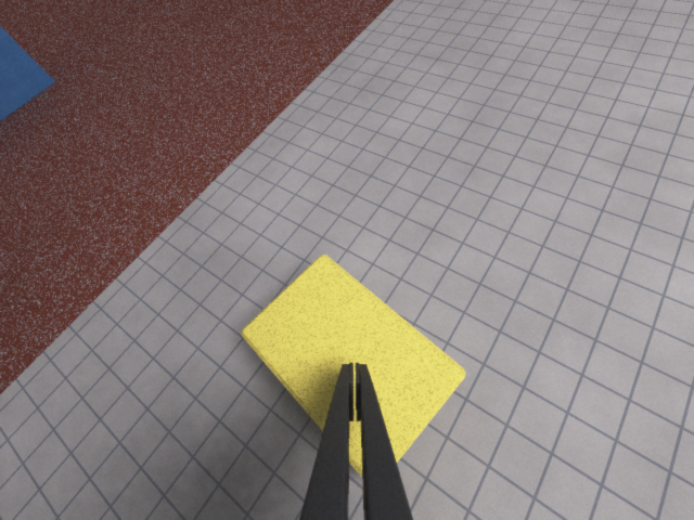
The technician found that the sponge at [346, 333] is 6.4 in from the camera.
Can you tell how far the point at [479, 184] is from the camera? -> 8.9 in.
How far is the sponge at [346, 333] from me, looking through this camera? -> 6.4 in.
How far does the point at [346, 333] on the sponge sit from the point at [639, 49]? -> It comes to 13 in.
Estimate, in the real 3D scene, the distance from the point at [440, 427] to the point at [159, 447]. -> I get 5.9 in.
